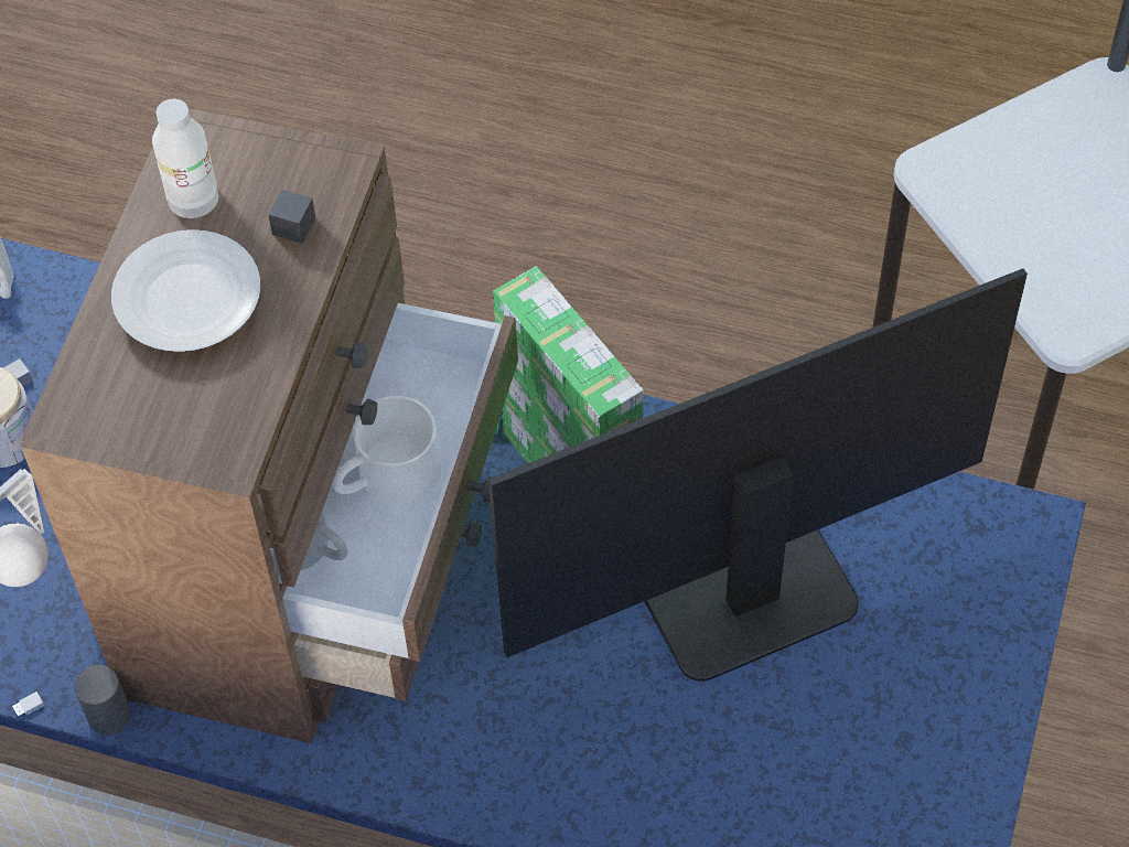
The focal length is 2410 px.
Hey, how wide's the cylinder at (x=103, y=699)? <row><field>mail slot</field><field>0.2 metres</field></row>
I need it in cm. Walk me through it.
Distance ≈ 259.5 cm
Opposite edges: (82, 708), (122, 692)
Span in pixels = √((122 - 82)² + (708 - 692)²) = 43 px
True span = distance × span in pixels / focal length = 259.5 × 43 / 2410 = 4.6 cm
